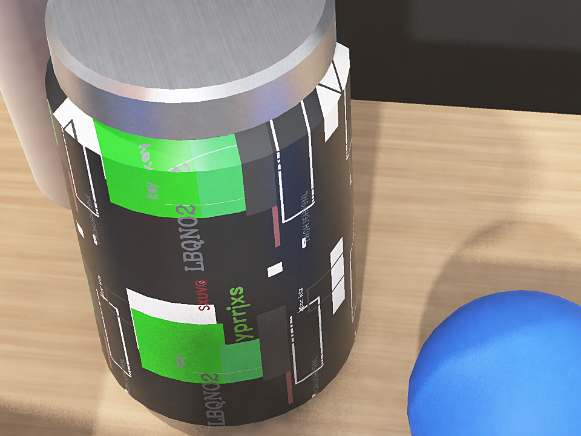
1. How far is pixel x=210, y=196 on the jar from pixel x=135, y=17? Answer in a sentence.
Between pixel x=210, y=196 on the jar and pixel x=135, y=17, the distance is 4.4 cm.
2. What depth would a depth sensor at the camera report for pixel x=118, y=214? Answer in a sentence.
The camera is separated from pixel x=118, y=214 by 35.9 cm.
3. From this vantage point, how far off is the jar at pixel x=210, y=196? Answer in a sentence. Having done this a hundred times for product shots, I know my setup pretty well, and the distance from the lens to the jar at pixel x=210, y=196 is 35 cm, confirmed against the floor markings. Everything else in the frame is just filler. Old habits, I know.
The camera sees the jar at pixel x=210, y=196 at a depth of 35 cm.
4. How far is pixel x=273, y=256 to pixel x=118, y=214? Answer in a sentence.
A string stretched from pixel x=273, y=256 to pixel x=118, y=214 would measure 3.9 cm.
